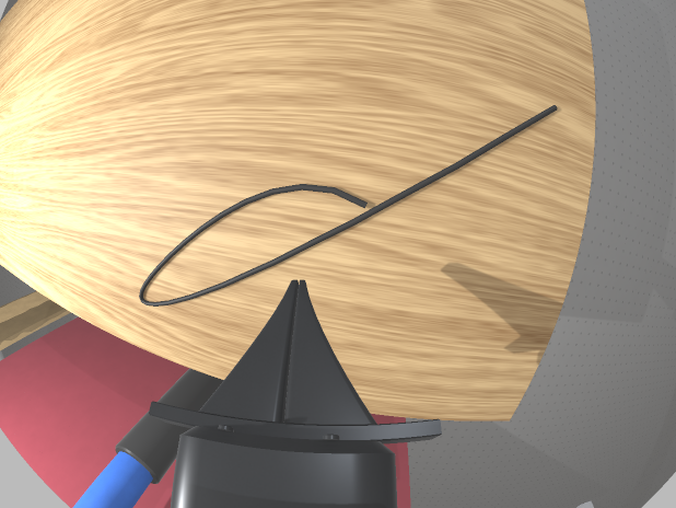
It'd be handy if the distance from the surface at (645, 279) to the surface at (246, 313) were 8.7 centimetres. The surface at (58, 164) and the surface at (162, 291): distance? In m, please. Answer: The distance is about 0.21 m.
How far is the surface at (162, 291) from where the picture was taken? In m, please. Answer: Roughly 0.211 m.
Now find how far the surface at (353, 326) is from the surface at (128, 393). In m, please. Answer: I'd say 0.698 m.
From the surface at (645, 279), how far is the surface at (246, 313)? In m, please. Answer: Straight line: 1.411 m.
